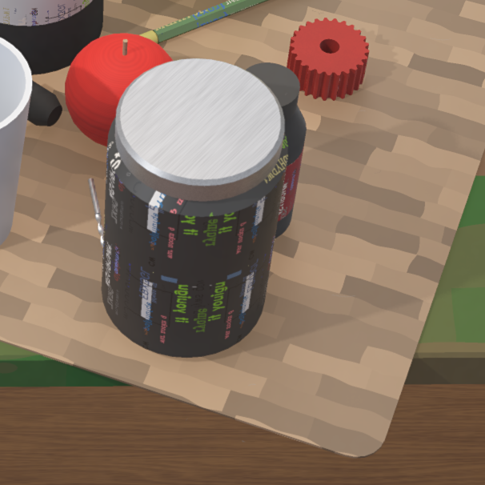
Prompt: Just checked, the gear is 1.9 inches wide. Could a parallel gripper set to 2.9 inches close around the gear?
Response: yep

